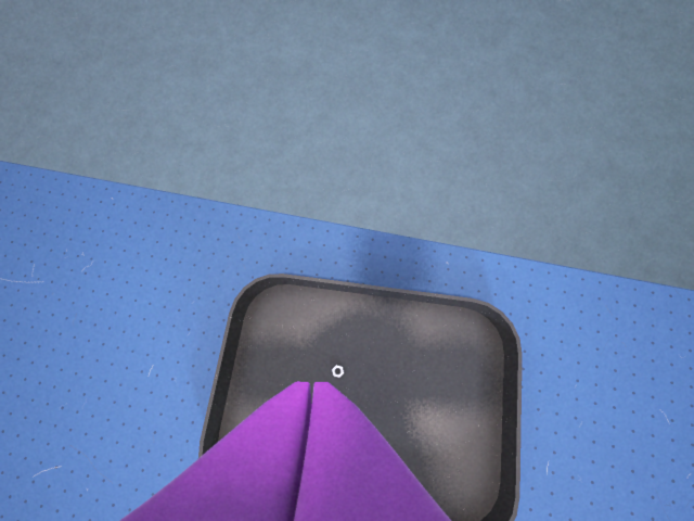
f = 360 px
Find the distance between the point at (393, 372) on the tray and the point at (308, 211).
88 centimeters
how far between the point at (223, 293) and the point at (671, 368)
42 centimeters
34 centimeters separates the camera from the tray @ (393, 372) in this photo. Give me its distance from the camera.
34 centimeters
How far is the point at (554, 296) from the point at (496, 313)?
8 centimeters
